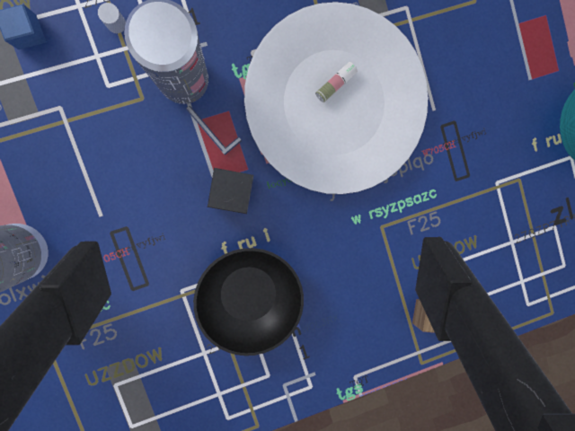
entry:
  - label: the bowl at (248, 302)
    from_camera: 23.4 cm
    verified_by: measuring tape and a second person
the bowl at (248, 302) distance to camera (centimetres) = 23.4
